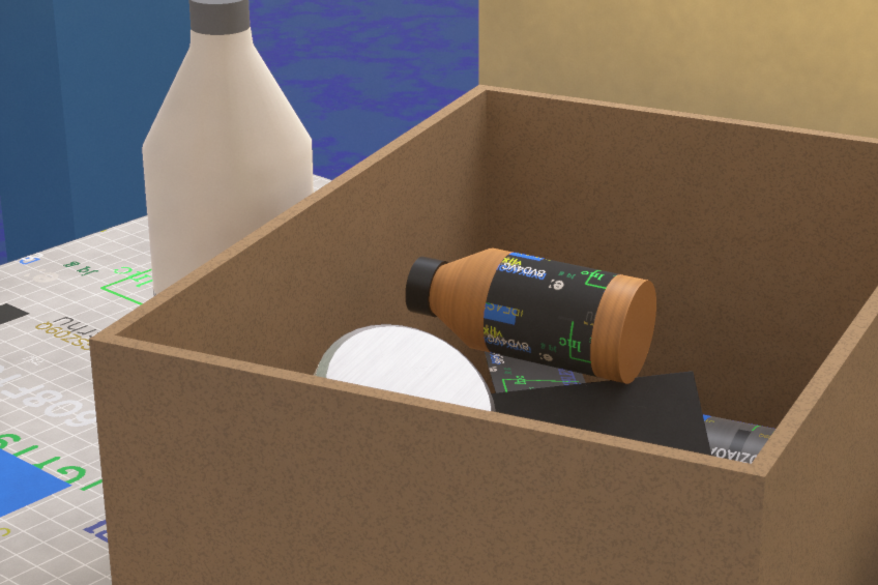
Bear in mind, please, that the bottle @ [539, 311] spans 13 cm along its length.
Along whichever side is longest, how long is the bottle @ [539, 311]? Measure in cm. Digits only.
13

